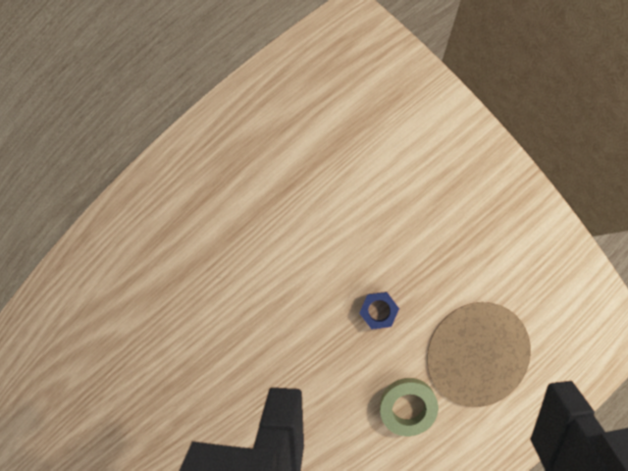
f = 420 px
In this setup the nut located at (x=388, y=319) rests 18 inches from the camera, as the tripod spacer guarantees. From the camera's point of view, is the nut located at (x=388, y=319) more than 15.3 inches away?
Yes
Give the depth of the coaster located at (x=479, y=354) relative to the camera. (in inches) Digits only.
17.9
